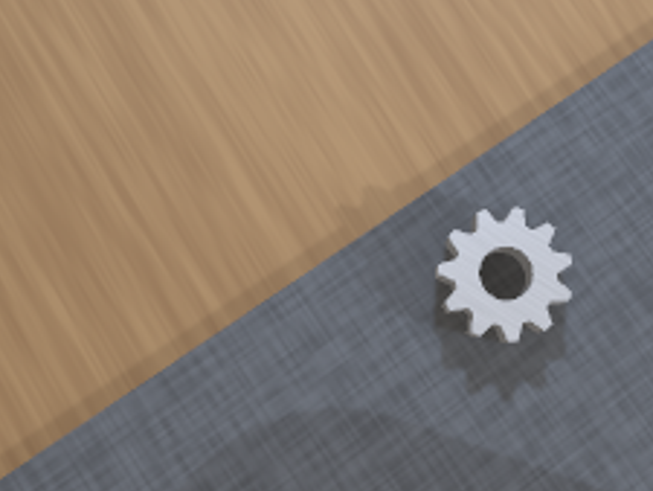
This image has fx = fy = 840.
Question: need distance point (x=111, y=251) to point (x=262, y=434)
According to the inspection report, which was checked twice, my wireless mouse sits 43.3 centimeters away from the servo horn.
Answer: 5.5 centimeters

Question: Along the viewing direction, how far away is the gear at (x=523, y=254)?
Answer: 18.2 centimeters

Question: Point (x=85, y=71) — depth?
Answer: 20.6 centimeters

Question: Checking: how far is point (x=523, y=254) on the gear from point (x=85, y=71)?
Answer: 11.2 centimeters

